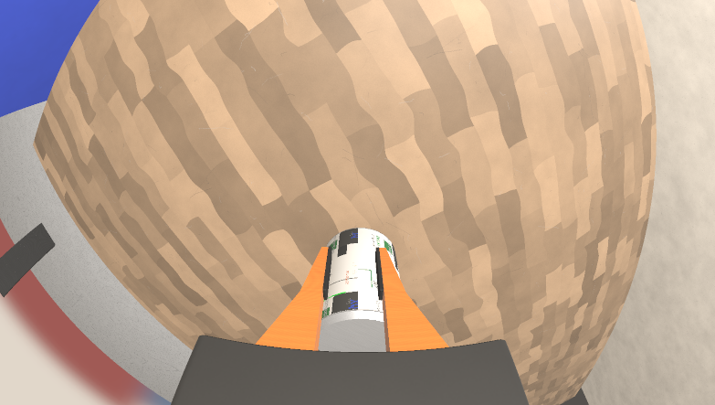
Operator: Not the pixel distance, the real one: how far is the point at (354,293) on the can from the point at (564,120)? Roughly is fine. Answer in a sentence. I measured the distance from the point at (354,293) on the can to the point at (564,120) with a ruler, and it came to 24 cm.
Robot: You said it's 24 cm.
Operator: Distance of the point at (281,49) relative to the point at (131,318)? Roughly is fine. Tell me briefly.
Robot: 231 cm
